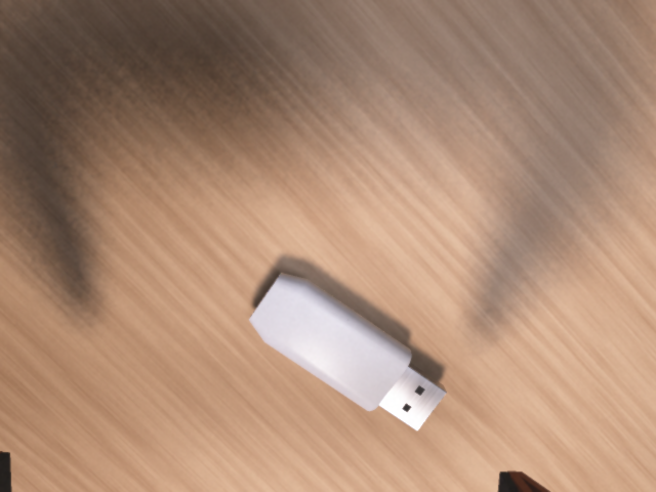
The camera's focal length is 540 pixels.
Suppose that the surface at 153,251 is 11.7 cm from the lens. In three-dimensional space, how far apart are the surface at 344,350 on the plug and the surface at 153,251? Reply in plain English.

Straight line: 4.6 cm.

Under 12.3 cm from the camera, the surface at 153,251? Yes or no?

Yes

